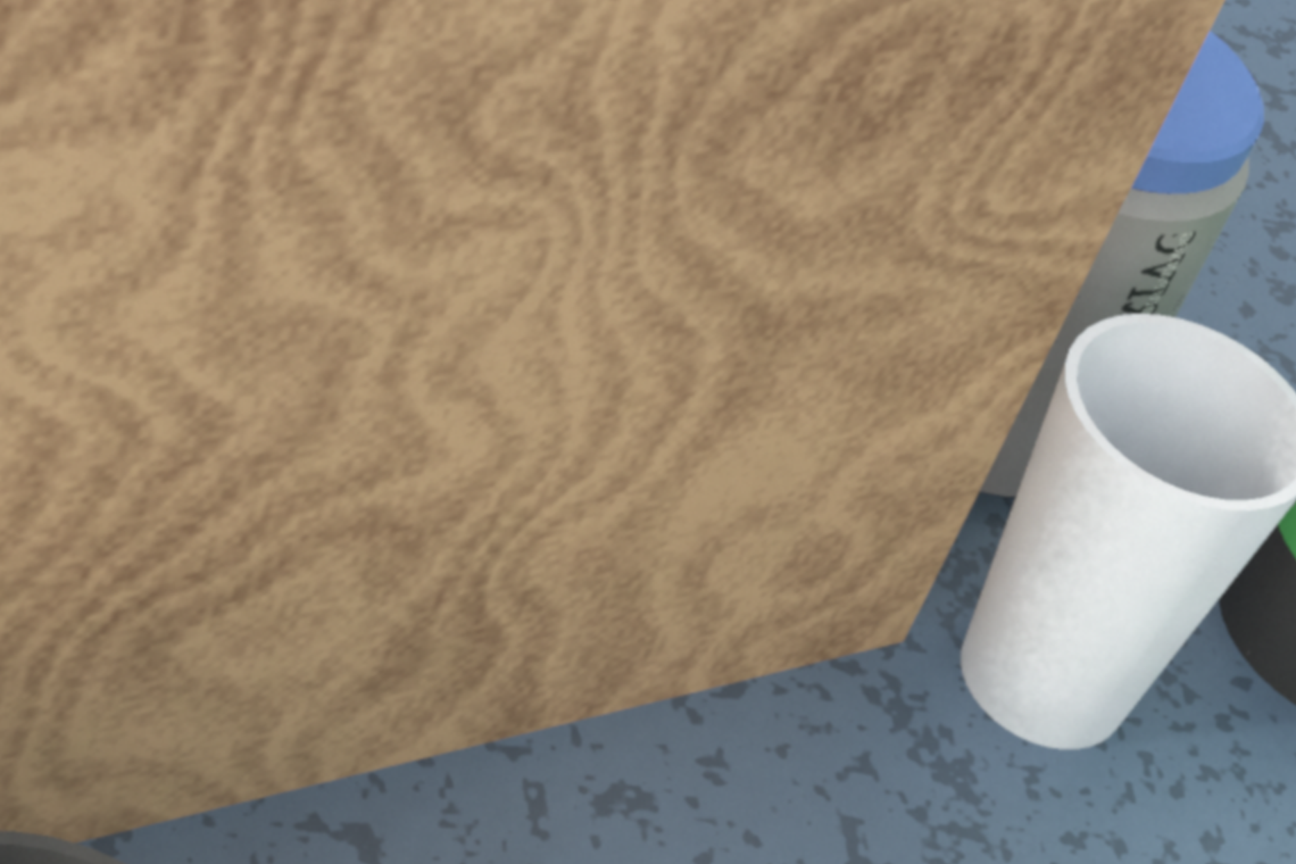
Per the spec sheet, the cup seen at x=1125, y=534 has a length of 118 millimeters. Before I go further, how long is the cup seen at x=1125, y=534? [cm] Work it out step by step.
True size ≈ 11.8 cm (as stated)
There's nothing to calculate: the length is 11.8 cm.
